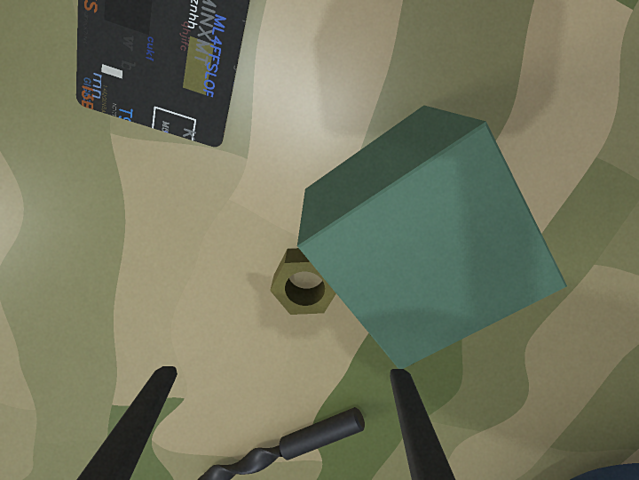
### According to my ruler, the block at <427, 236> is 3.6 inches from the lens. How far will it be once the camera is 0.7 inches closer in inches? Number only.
2.9

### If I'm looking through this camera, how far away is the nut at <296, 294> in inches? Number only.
6.1

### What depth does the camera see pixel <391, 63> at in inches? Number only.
4.9

